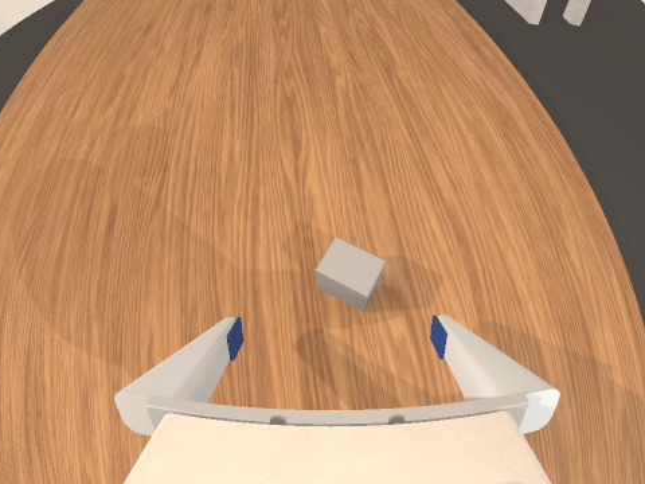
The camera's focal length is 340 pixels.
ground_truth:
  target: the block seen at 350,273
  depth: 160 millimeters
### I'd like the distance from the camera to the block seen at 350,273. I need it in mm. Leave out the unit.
160

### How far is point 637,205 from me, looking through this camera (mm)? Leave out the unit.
824

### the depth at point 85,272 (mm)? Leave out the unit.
205

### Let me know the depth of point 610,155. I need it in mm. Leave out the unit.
919

